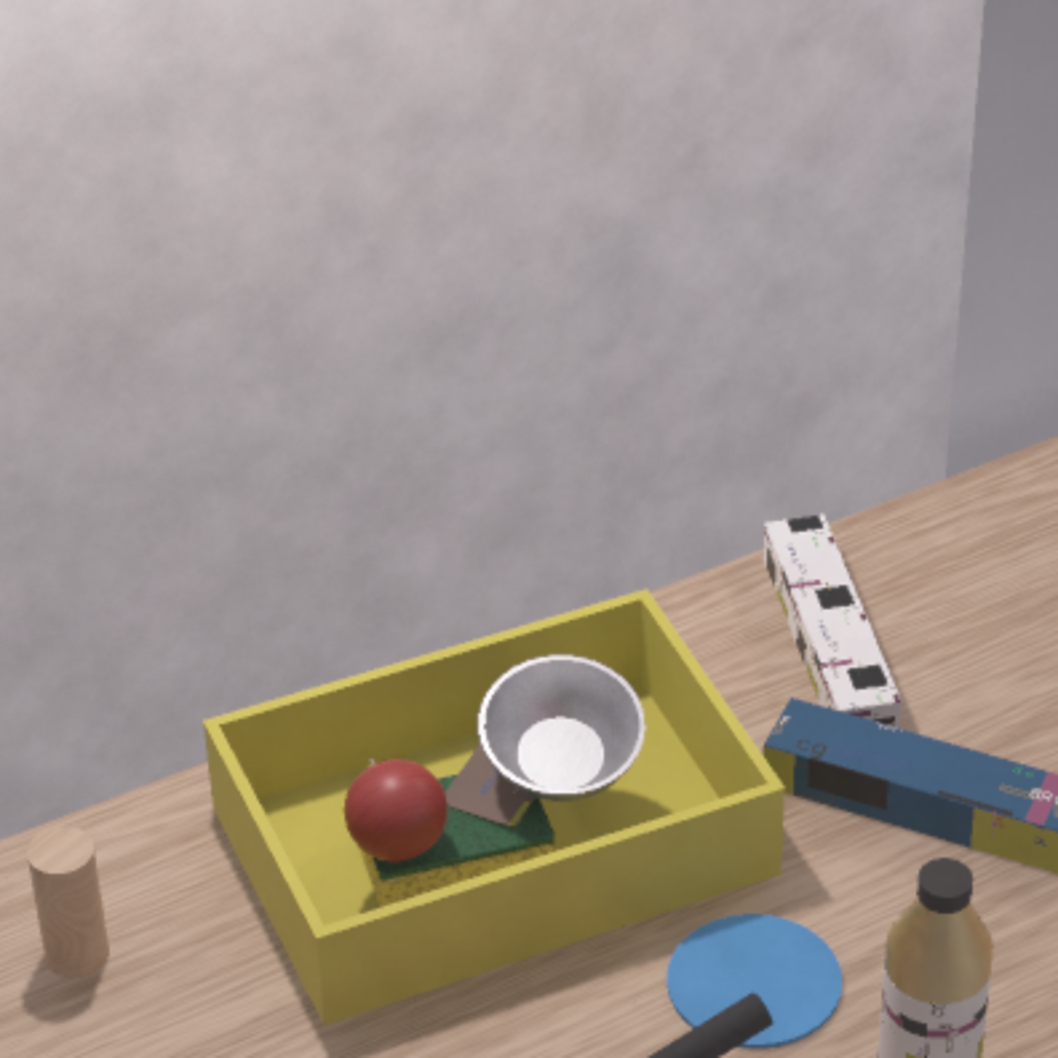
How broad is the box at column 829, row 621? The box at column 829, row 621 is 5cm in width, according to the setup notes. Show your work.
Real span ≈ 5.0 cm, as given
Answer: 5.0 cm
